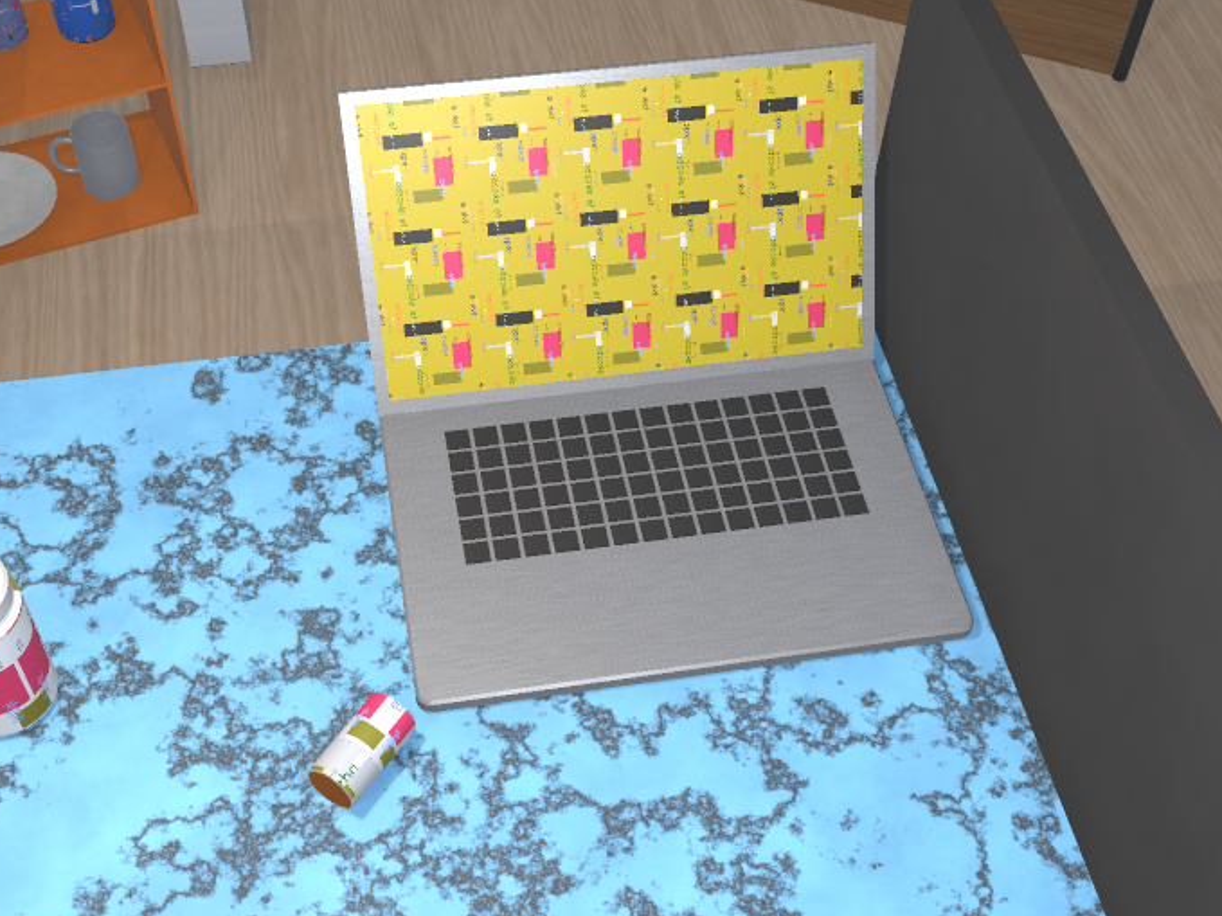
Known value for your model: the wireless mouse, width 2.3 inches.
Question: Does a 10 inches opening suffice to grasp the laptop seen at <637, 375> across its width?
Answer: No

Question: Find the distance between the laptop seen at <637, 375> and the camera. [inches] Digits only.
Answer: 44

